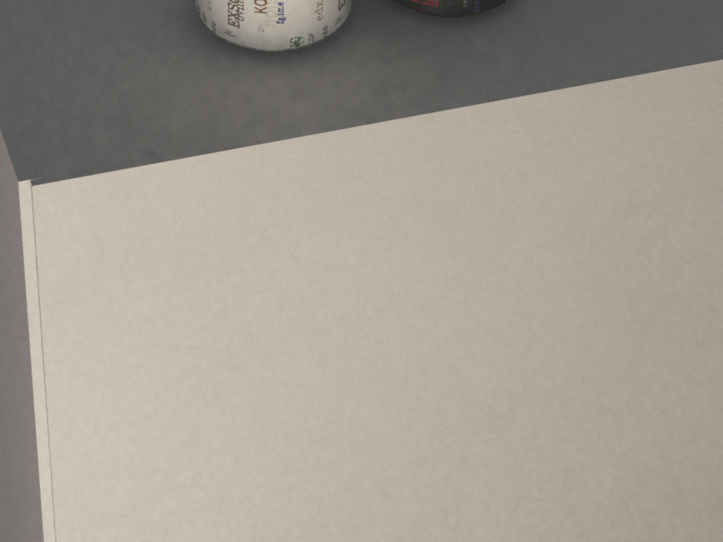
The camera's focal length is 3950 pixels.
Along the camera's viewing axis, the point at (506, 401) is 1.75 meters out.
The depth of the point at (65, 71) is 1.64 meters.
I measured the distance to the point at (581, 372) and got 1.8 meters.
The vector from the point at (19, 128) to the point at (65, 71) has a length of 0.04 meters.
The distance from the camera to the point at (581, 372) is 1.8 meters.
